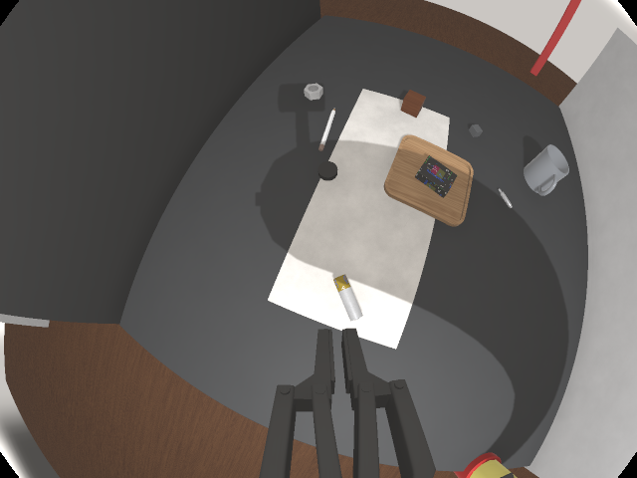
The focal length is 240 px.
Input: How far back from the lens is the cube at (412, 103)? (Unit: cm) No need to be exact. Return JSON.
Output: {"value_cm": 43}
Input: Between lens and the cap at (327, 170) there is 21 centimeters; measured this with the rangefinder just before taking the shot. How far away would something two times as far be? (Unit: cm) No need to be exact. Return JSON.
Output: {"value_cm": 42}
